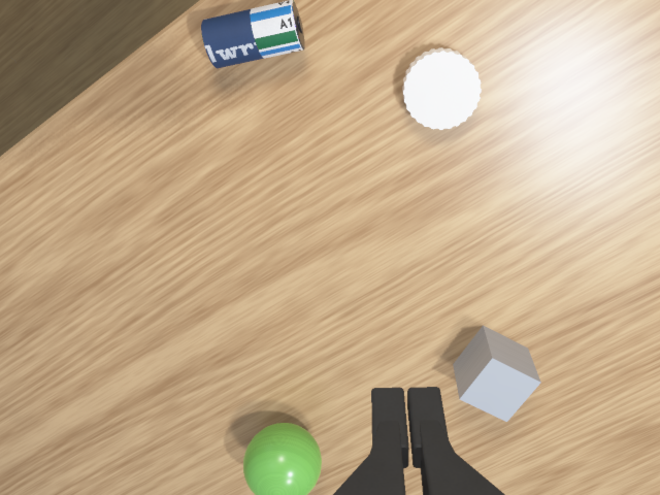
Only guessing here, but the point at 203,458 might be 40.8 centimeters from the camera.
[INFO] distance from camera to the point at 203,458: 49 centimeters
